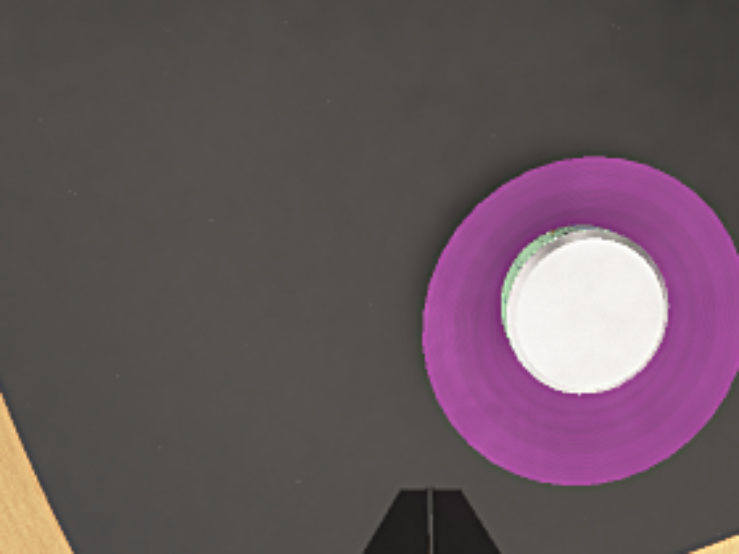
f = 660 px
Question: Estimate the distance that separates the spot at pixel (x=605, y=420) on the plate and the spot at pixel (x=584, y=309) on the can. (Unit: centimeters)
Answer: 8.5 centimeters

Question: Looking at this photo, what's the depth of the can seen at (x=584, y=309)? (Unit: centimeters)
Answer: 31.3 centimeters

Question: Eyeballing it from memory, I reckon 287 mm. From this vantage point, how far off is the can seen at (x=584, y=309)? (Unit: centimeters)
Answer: 31.3 centimeters

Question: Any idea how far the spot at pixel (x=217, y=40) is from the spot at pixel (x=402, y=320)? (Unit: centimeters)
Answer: 18.7 centimeters

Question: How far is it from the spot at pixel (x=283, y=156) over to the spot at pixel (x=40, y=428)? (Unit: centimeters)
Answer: 24.3 centimeters

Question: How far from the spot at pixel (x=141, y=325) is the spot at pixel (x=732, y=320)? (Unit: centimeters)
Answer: 34.1 centimeters

